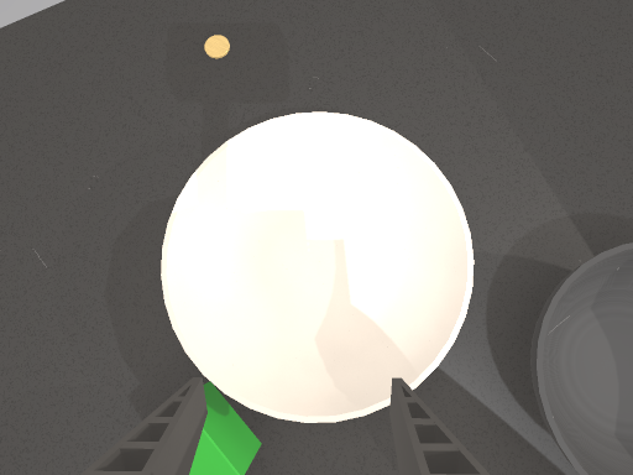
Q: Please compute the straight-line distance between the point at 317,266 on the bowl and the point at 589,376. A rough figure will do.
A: about 0.17 meters
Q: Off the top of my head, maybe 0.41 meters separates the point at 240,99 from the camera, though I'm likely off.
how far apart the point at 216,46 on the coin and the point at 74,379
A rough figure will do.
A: about 0.24 meters
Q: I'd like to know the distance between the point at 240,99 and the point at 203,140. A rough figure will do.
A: about 0.04 meters
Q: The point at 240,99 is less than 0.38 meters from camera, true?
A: yes
